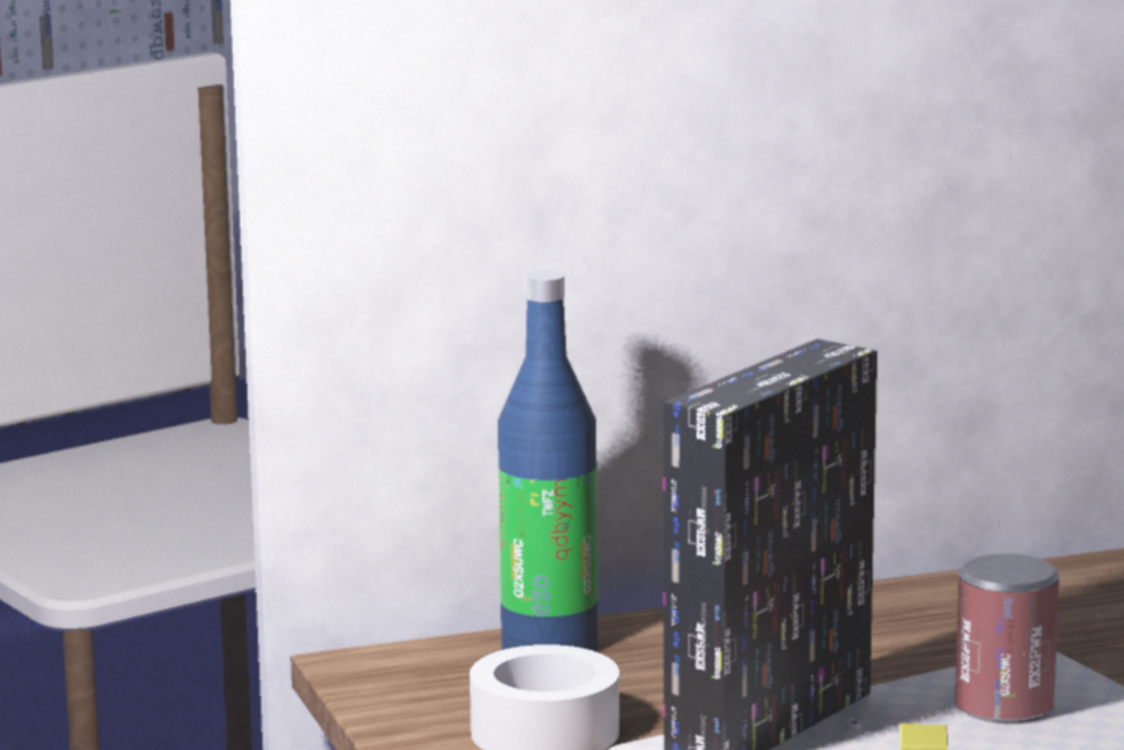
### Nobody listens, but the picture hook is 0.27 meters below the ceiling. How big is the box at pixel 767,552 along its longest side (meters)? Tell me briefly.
Probably 0.28 meters.

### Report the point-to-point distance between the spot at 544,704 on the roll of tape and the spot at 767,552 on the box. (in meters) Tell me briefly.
~0.19 meters

